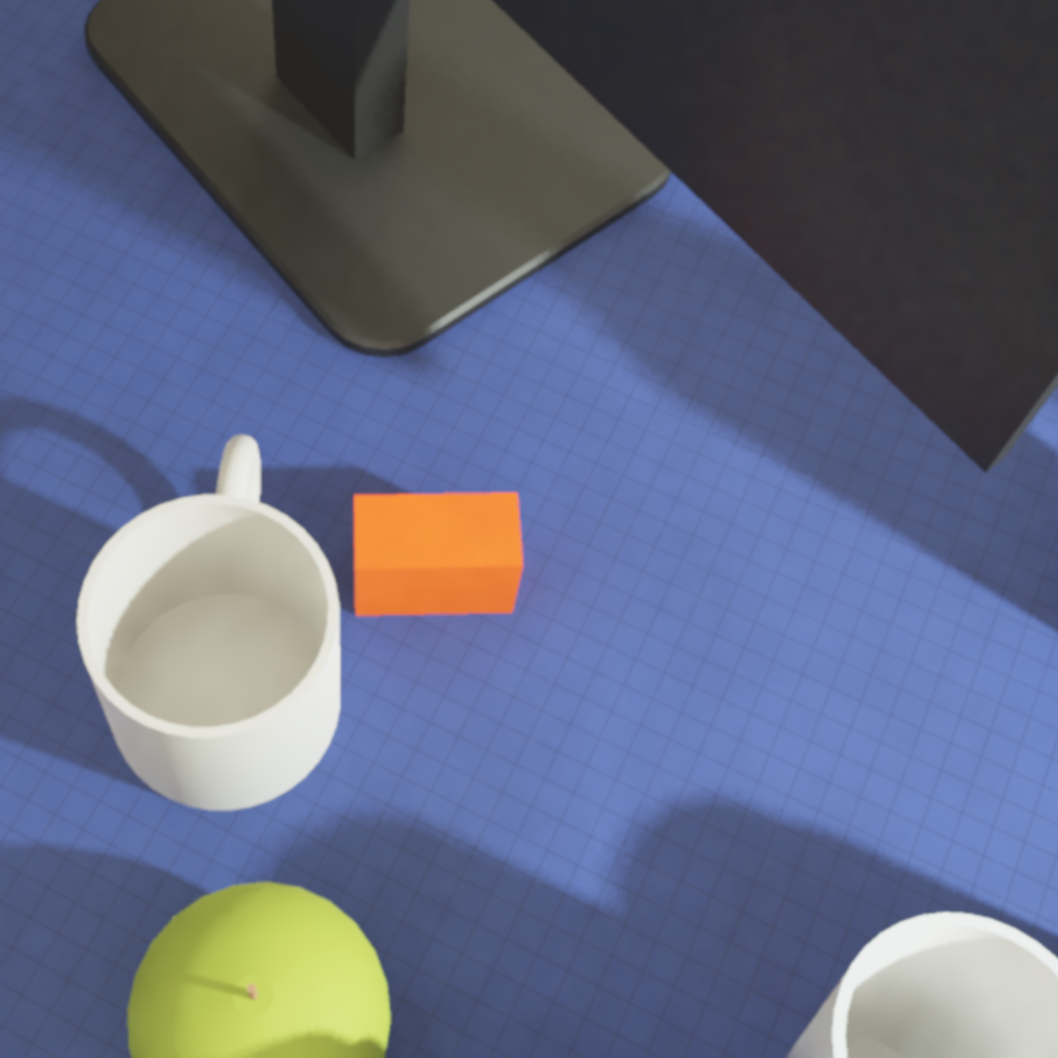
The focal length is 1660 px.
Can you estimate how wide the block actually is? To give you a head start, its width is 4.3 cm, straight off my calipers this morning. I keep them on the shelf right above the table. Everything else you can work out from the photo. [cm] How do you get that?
Real size = 4.3 cm (given)
There's nothing to calculate: the width is 4.3 cm.
